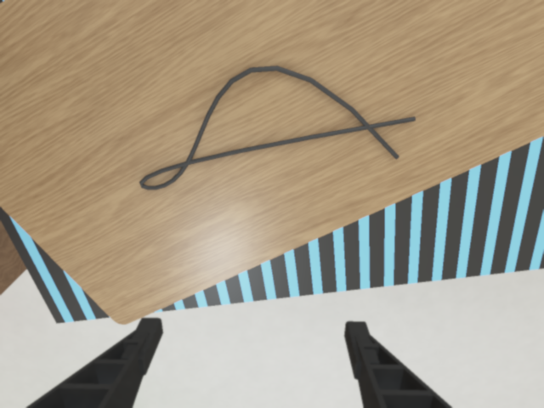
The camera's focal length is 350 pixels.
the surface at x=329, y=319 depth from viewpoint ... 155 centimeters
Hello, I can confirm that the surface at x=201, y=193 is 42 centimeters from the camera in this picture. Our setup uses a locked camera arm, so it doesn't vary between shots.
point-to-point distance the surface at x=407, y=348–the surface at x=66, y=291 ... 157 centimeters
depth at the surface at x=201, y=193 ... 42 centimeters
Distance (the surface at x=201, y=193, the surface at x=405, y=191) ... 25 centimeters
